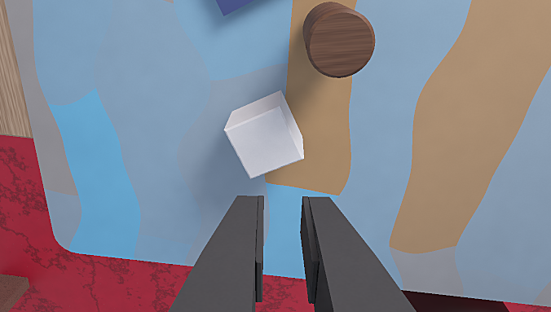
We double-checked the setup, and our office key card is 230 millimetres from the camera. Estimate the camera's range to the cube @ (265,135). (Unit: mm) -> Around 210 millimetres.
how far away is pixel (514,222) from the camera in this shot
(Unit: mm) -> 270 millimetres.
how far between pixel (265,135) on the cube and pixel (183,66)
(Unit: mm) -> Just about 72 millimetres.
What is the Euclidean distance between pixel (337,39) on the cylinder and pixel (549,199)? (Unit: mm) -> I get 203 millimetres.
